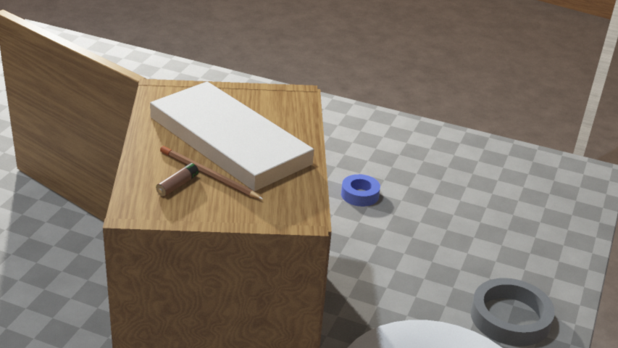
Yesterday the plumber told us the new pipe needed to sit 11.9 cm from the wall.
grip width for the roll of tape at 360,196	5.6 cm
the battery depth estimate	92.8 cm
